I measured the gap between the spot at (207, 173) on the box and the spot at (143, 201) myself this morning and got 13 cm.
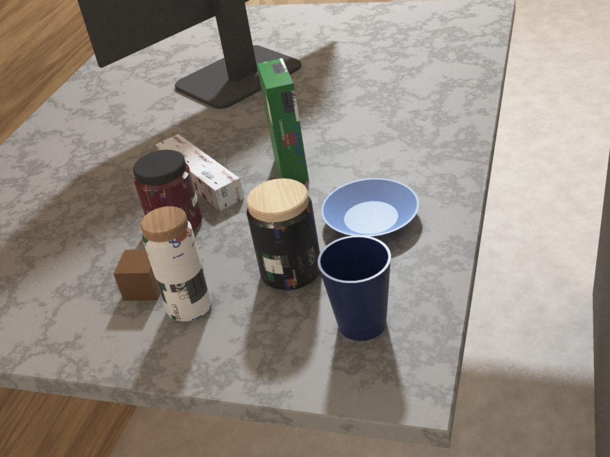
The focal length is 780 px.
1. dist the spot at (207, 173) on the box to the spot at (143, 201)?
13 cm.
